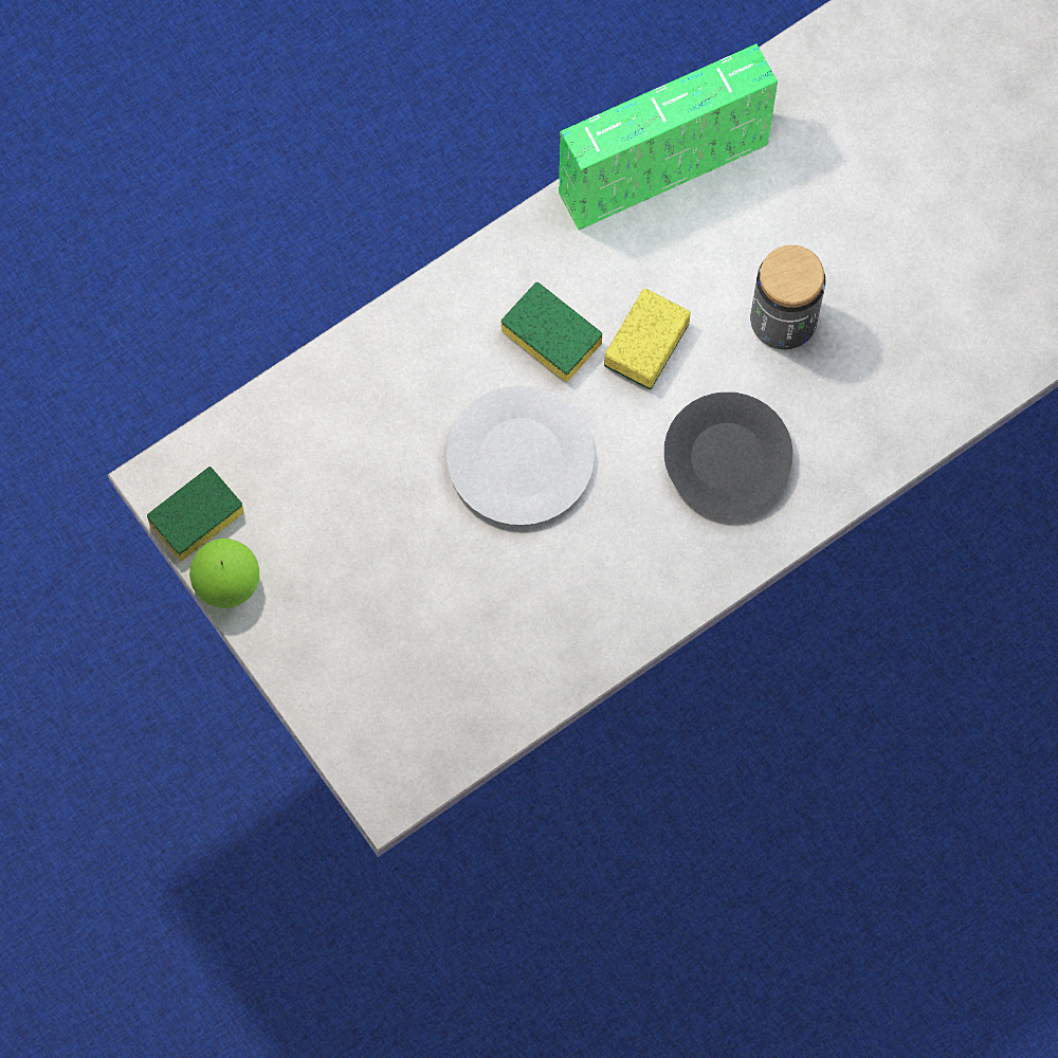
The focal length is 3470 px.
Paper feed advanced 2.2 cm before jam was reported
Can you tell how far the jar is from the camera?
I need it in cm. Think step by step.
Real size: about 7.9 cm
Endpoints: (755, 291), (821, 302)
Size in pixels = sqrt((821 - 755)^2 + (302 - 291)^2) = 67 px
Depth = focal length * real size / size in pixels = 3470 * 7.9 / 67 = 409.1 cm
